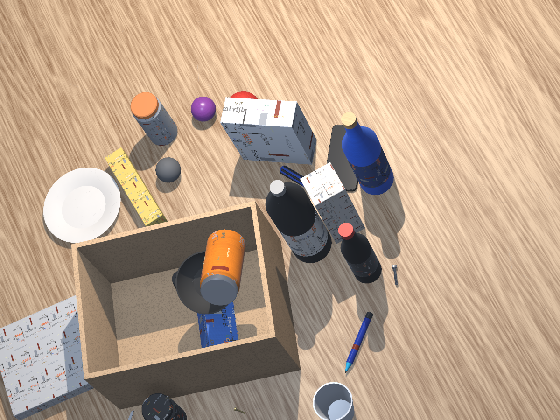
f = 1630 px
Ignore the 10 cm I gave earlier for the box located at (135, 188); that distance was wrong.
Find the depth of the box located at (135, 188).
363 cm.
